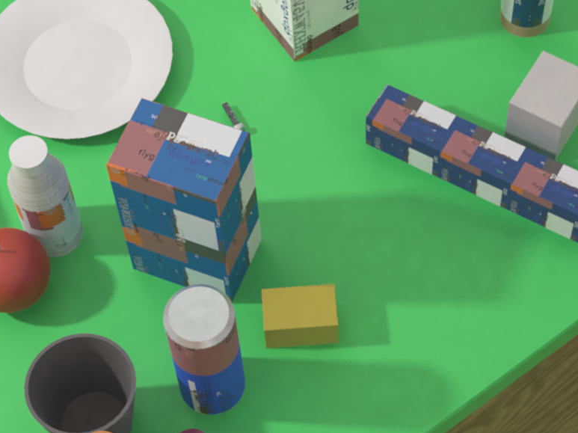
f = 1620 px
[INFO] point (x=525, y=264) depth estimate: 135.3cm
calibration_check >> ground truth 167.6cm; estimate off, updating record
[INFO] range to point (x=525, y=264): 167.6cm
